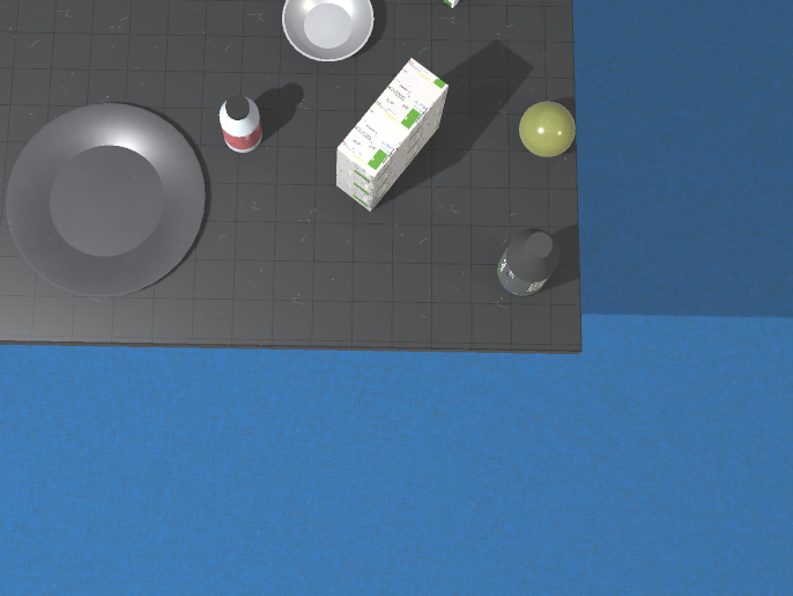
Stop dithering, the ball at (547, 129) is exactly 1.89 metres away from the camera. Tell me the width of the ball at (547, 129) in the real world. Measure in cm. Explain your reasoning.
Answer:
Depth = 189.0 cm (your figure)
Edge pixels: (519, 129), (575, 129)
Size in the image = 575 − 519 = 56 px
Focal length ≈ 1520 px
True size = depth × size in the image ÷ focal length = 189.0 × 56 ÷ 1520 = 7.0 cm
